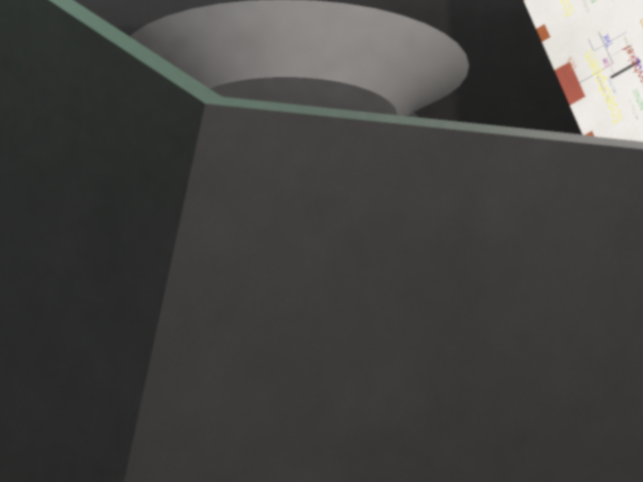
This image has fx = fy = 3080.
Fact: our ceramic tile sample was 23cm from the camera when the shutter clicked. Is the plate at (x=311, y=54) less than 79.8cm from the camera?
No.
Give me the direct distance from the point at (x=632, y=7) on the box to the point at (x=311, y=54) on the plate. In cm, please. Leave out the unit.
13.5
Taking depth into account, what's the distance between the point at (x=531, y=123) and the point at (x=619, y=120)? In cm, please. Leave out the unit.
23.3
